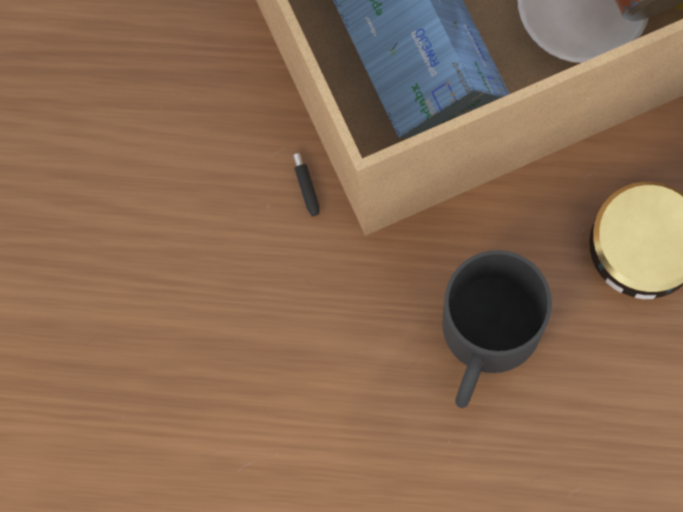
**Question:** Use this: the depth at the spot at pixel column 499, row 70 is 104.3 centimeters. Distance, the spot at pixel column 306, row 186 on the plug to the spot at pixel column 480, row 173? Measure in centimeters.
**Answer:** 12.1 centimeters

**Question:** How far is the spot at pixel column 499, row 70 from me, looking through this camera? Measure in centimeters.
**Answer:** 104.3 centimeters

